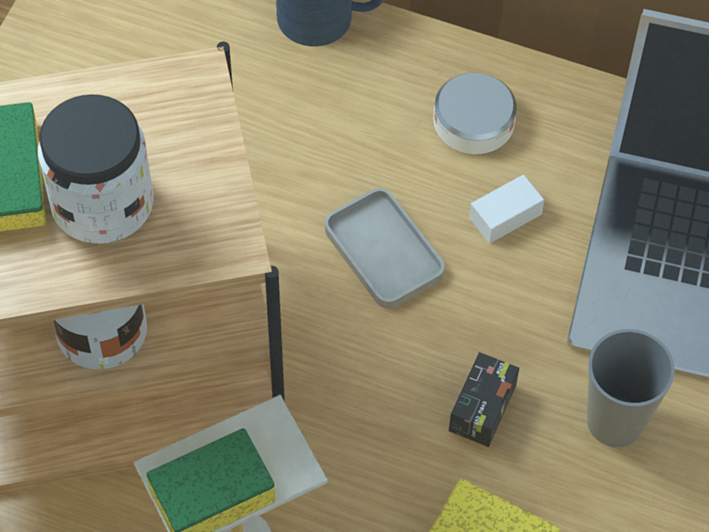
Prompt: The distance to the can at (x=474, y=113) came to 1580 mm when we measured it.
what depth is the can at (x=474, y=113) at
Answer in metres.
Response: 1.58 meters

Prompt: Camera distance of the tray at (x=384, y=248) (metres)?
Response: approximately 1.54 meters

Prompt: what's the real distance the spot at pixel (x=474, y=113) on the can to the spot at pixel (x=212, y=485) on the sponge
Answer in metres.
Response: approximately 0.46 meters

